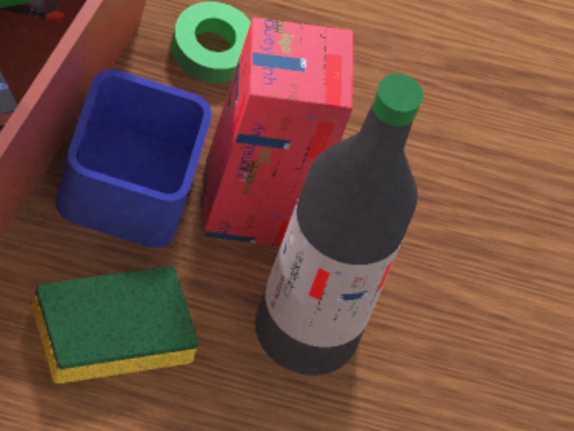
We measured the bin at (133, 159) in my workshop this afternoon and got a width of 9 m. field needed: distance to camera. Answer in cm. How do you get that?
9 m can't be right, so I'll go by the picture.
Actual size ≈ 9.4 cm
Opposite edges: (73, 140), (192, 177)
Size in pixels = √((192 - 73)² + (177 - 140)²) = 125 px
Focal length ≈ 3310 px
Depth = focal length × actual size / size in pixels = 3310 × 9.4 / 125 = 248.9 cm
